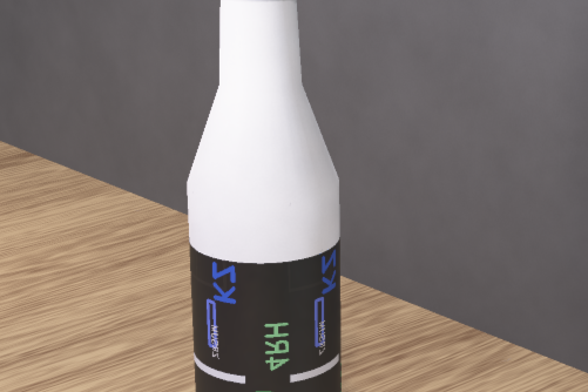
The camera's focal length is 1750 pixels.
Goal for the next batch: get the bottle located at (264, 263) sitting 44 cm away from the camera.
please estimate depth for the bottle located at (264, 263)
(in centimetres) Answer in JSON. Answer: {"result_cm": 67}
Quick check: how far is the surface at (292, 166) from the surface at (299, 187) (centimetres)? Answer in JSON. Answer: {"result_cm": 0.8}
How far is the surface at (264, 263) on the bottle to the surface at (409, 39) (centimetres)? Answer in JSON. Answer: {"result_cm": 25.2}
